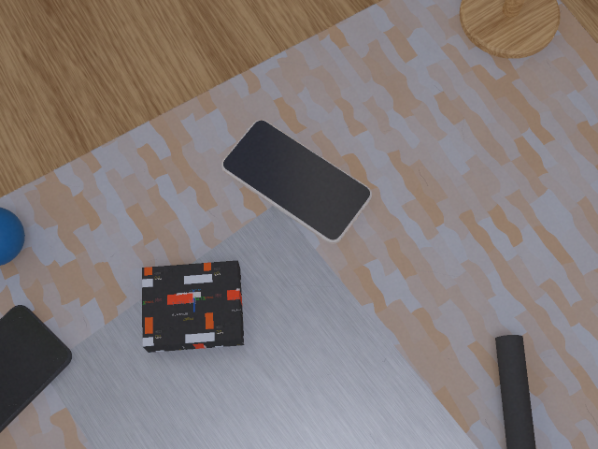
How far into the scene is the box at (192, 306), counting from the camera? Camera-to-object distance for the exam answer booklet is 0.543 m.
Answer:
0.716 m.
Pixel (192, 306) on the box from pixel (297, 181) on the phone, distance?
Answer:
0.164 m.
